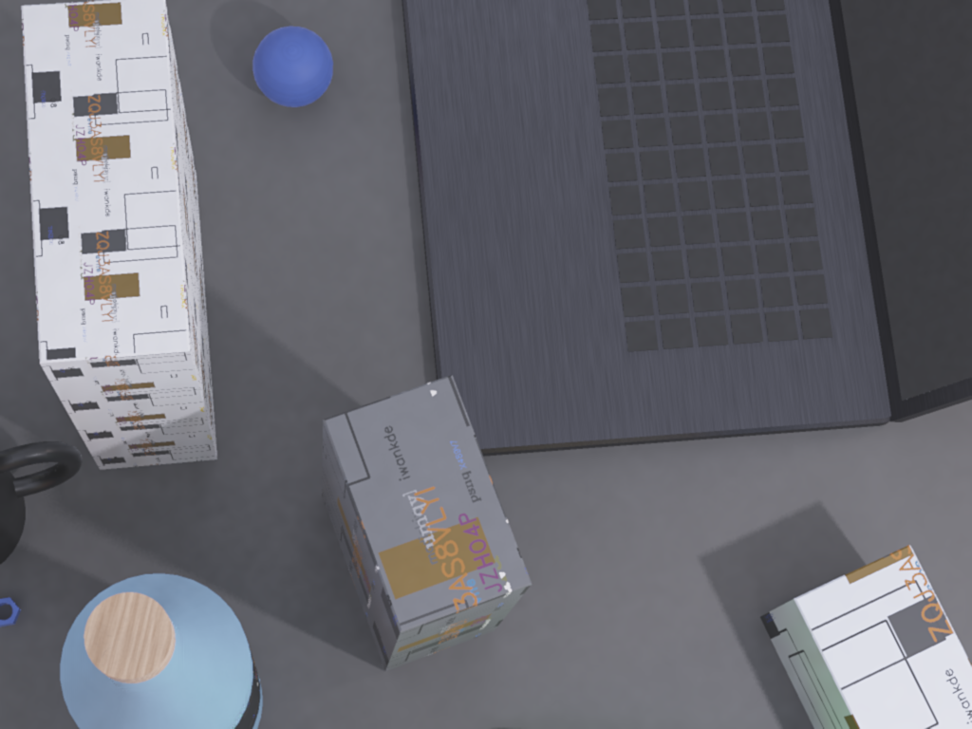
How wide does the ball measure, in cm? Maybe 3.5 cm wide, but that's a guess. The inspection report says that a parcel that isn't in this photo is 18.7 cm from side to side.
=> 4.2 cm
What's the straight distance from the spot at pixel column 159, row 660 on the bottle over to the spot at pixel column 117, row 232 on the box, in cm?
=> 20.2 cm
